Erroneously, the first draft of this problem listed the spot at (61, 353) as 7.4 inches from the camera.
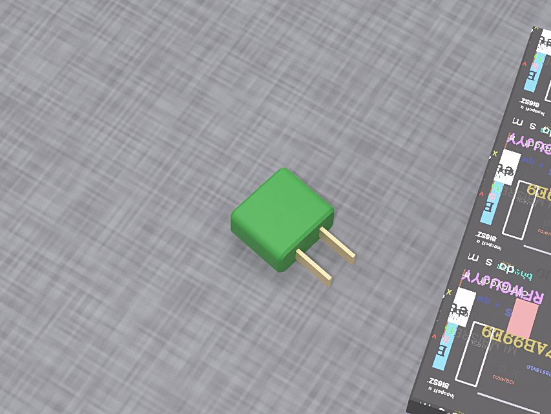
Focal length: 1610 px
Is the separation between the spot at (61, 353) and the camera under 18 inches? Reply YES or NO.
NO
